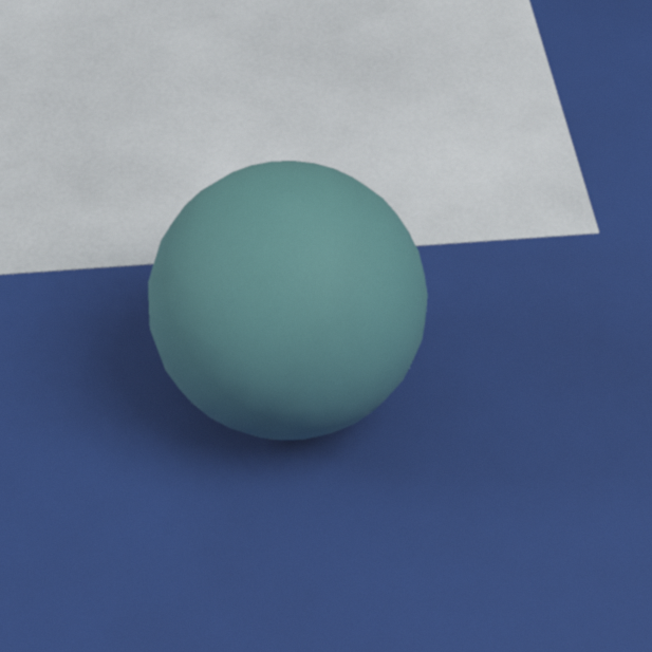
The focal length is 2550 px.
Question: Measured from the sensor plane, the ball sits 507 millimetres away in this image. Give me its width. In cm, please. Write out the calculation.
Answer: Distance: about 50.7 cm (as stated)
Edges: (188, 398), (385, 202)
Apparent size = sqrt((385 - 188)^2 + (398 - 202)^2) = 278 px
Physical size = distance * apparent size / focal length = 50.7 * 278 / 2550 = 5.5 cm
